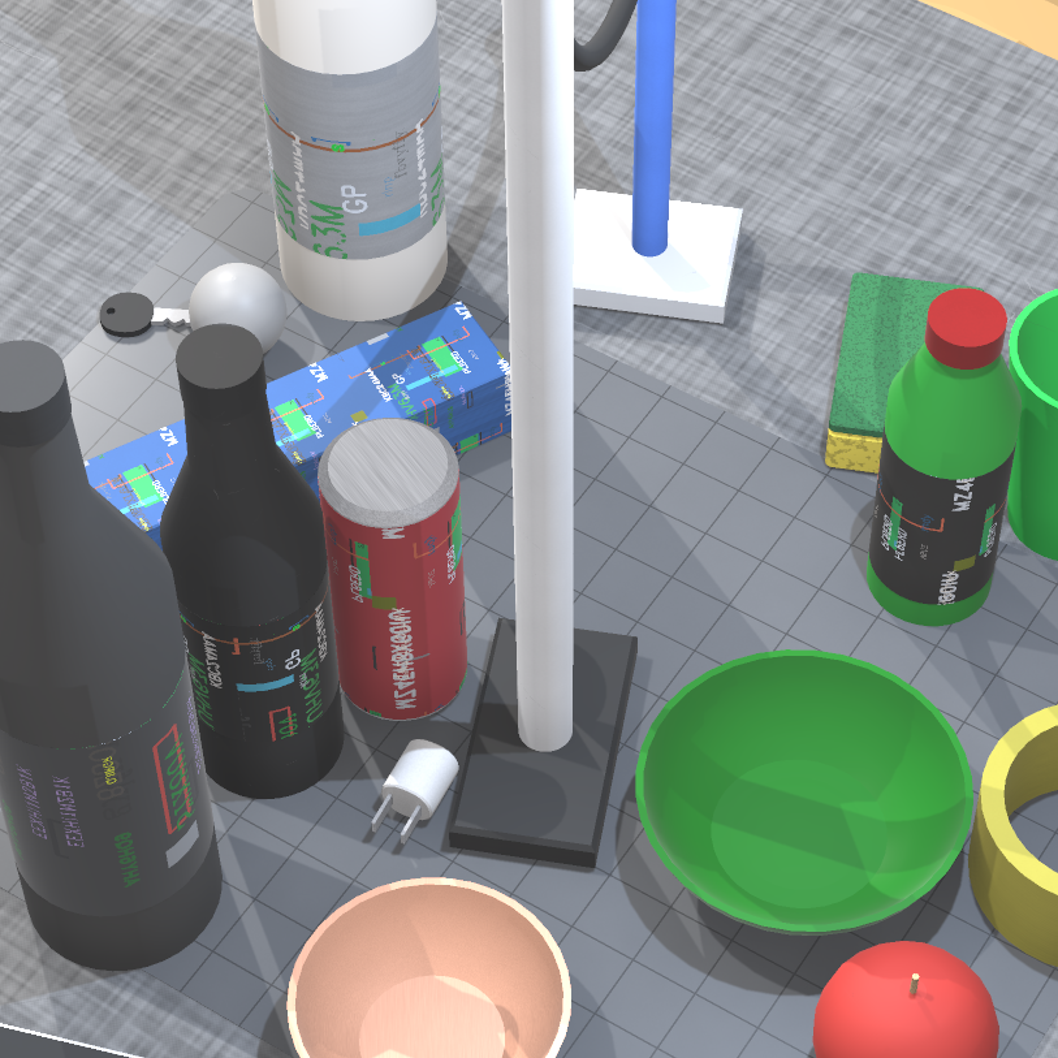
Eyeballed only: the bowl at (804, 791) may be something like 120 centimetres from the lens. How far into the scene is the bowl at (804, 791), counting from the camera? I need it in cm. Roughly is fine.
Approx. 124 centimetres.
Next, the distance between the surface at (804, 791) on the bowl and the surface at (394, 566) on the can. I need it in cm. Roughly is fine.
Approx. 19 centimetres.
